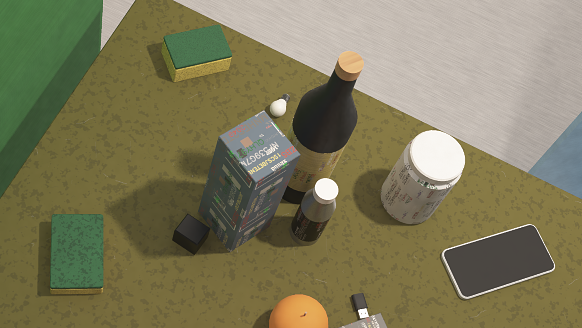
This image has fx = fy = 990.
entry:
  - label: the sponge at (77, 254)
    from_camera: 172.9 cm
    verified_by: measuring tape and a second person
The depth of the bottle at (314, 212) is 174.6 cm.
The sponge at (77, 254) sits 172.9 cm from the camera.
